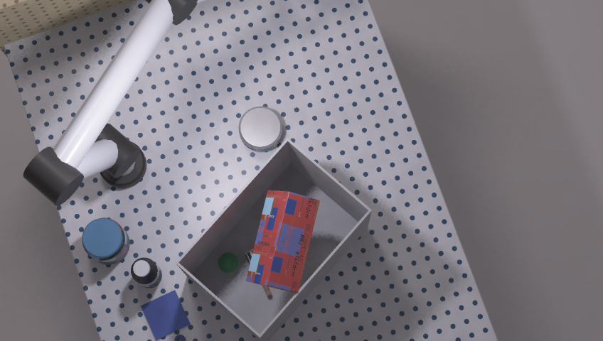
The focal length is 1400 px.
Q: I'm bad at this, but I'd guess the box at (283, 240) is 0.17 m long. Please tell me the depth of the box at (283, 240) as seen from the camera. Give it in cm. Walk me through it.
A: Real span ≈ 16.9 cm
Edge pixels: (271, 287), (294, 193)
Apparent span = √((294 - 271)² + (287 - 193)²) = 97 px
Depth = focal length × real span / apparent span = 1400 × 16.9 / 97 = 243.9 cm
